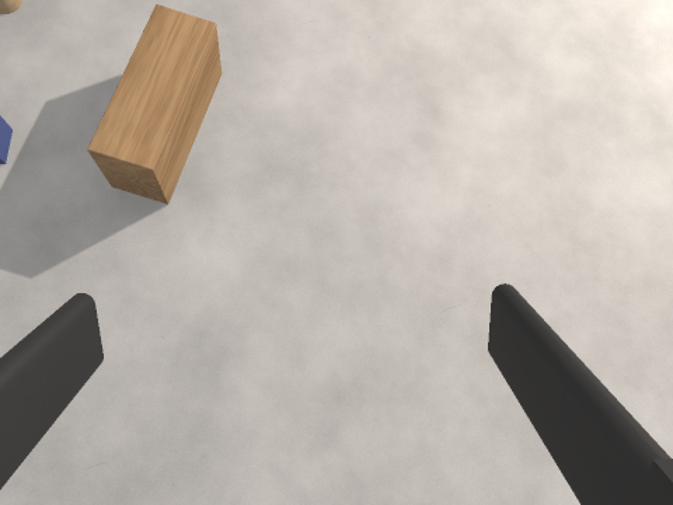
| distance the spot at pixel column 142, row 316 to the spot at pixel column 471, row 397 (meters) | 0.19 |
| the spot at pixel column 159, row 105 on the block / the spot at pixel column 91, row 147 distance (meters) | 0.04 |
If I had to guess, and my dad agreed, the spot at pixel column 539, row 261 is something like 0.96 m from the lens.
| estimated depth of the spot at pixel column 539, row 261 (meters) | 0.34 |
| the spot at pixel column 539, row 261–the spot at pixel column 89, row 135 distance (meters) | 0.29 |
